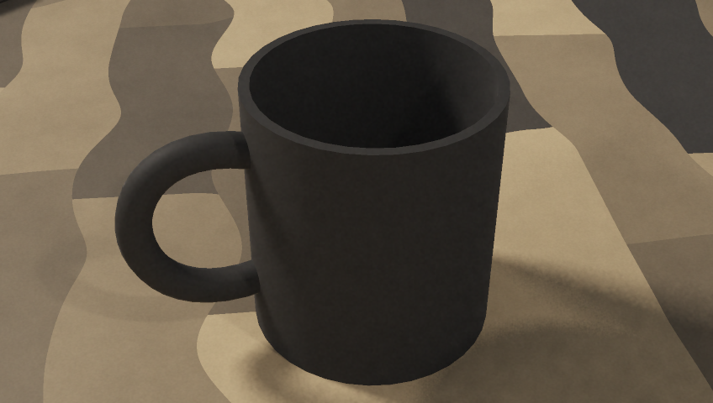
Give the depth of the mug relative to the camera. 9.6 inches
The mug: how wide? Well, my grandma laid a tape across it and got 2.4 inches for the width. 2.4 inches
